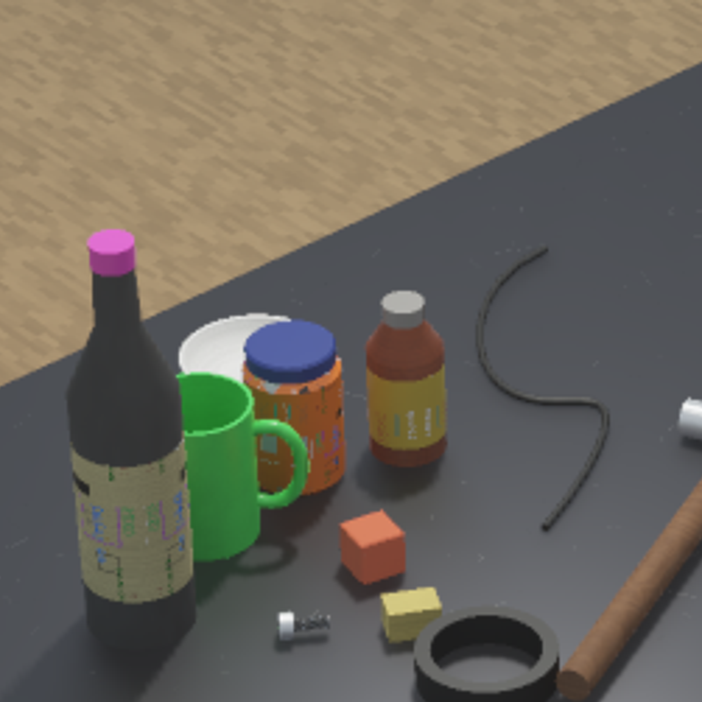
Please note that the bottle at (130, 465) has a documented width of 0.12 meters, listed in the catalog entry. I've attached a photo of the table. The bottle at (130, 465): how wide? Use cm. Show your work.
Real size = 12.0 cm (from the question)
There's nothing to calculate: the width is 12.0 cm.
